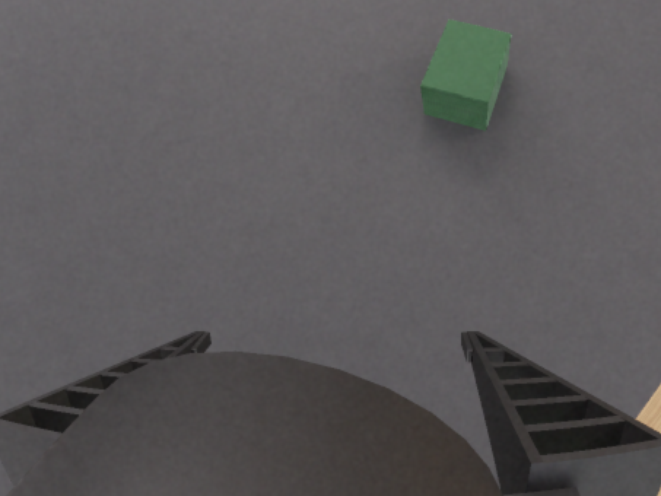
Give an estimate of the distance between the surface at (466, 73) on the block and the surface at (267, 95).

It's about 11.7 cm.

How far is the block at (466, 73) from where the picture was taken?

It's 20.5 cm away.

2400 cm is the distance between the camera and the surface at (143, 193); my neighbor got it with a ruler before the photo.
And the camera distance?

2400 cm can't be right. It looks like about 26.9 cm.

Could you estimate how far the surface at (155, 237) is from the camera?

Somewhere near 25.8 cm.

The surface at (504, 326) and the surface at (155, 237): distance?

The distance is about 19.4 cm.

